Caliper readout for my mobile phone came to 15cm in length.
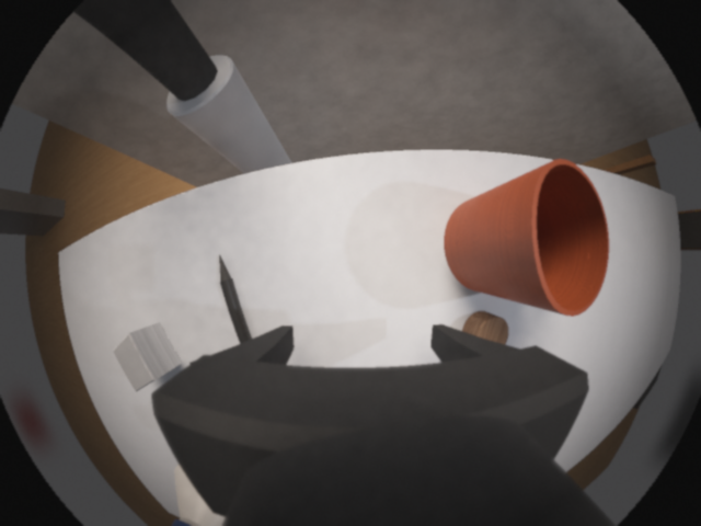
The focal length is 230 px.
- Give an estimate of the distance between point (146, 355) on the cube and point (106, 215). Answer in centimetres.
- 153.4 cm.
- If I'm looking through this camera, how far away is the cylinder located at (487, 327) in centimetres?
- 16.2 cm.
